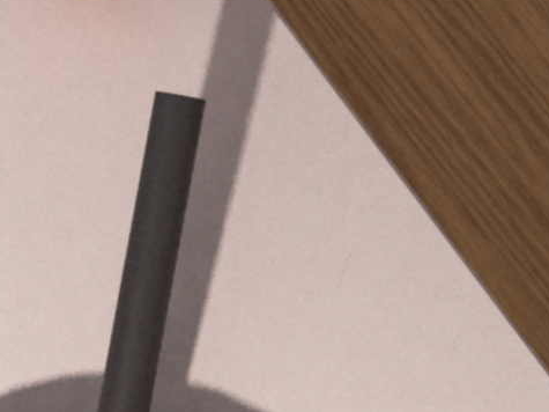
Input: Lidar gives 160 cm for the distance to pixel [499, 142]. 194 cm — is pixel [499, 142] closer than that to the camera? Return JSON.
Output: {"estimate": true}
